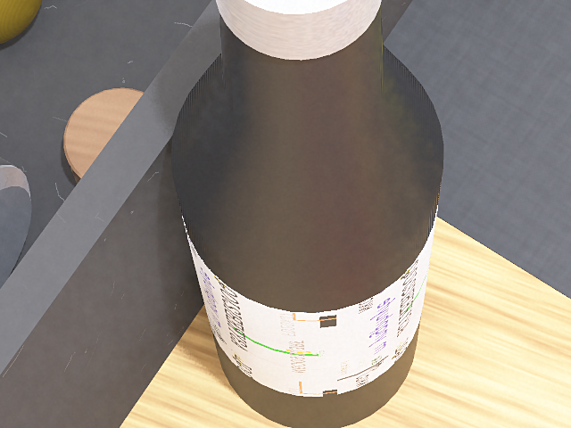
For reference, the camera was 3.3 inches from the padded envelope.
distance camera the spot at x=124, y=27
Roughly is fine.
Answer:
21 inches
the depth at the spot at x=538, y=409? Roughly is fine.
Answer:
19 inches
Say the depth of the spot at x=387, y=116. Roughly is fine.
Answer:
13 inches
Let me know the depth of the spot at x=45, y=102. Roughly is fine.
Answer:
20 inches
